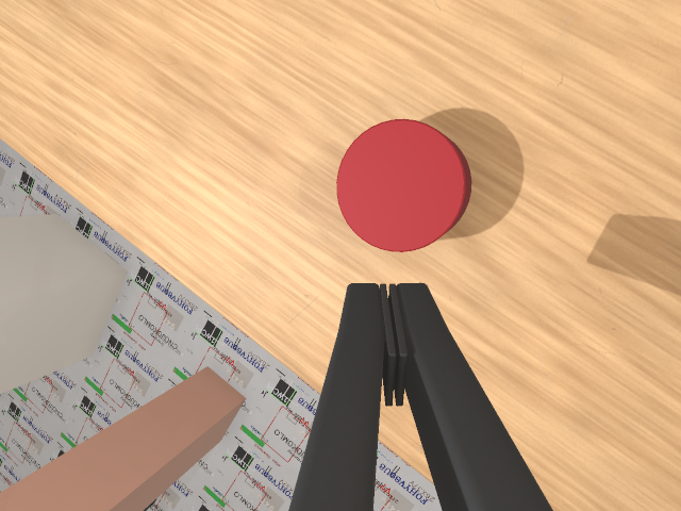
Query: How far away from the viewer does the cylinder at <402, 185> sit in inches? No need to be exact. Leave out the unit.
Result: 6
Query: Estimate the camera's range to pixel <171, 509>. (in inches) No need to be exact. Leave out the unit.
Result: 58
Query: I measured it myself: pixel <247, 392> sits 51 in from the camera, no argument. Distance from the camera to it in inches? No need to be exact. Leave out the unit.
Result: 51
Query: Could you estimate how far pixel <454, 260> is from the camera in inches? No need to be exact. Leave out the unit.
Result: 7
